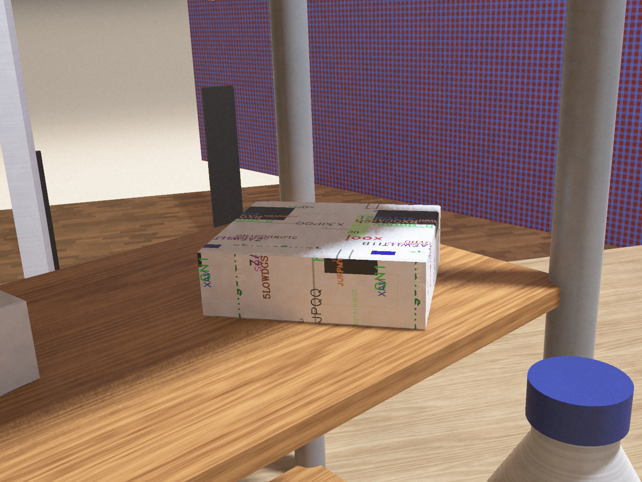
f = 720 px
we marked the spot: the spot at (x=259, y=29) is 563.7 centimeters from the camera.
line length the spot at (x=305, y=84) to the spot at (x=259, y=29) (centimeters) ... 541.4
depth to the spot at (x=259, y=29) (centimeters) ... 563.7
